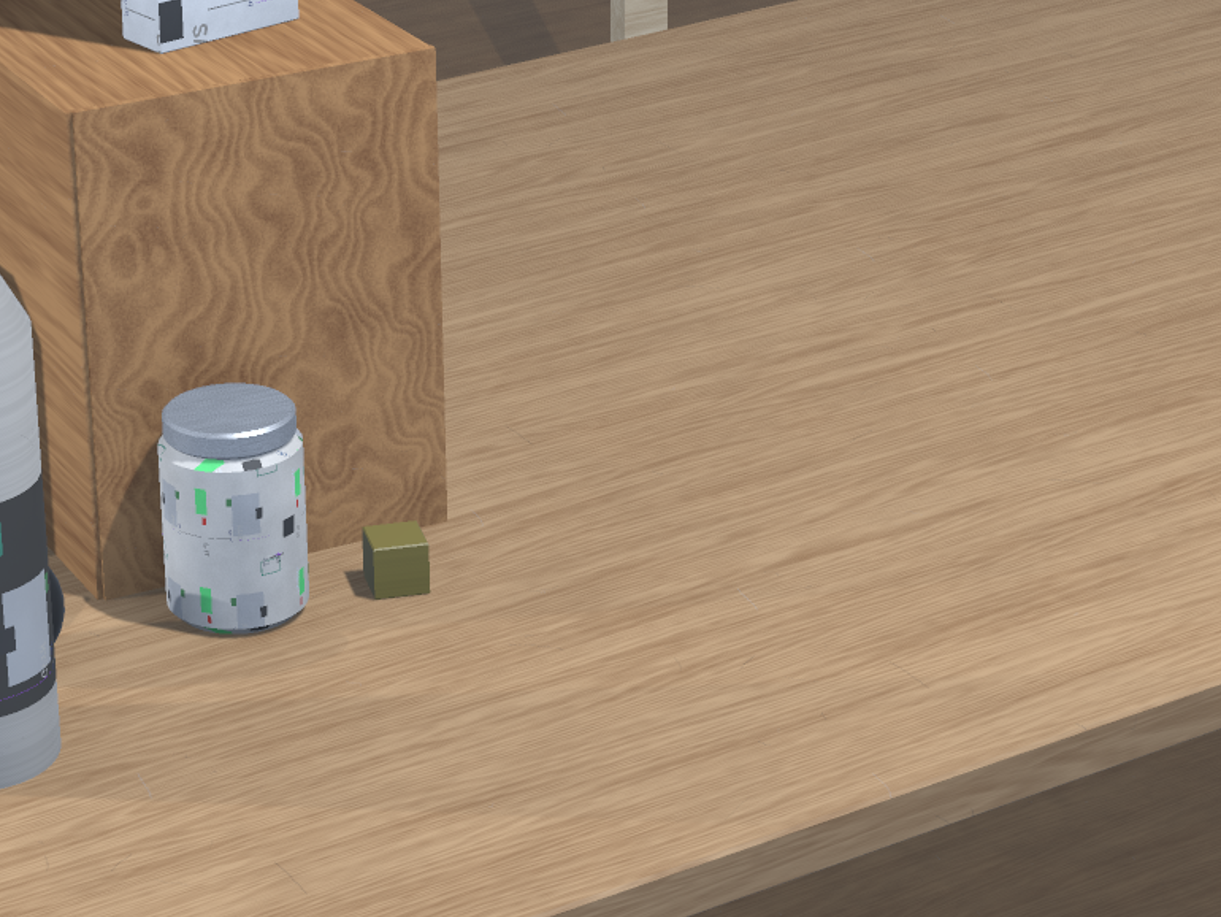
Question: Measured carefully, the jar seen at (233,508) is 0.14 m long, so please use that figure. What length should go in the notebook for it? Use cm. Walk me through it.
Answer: Real size = 14.0 cm, as given
So the length is 14.0 cm.
